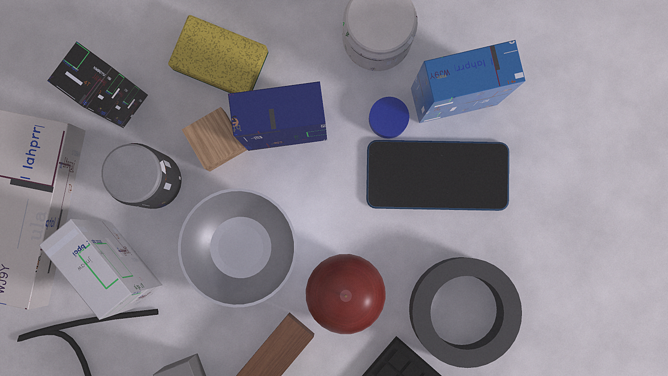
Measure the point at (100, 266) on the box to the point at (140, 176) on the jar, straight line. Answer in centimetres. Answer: 9.9 cm
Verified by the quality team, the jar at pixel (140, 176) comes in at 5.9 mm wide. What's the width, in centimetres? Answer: 5.9 mm can't be right. It looks like about 5.9 cm.
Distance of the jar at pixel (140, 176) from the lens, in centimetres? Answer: 96.6 cm
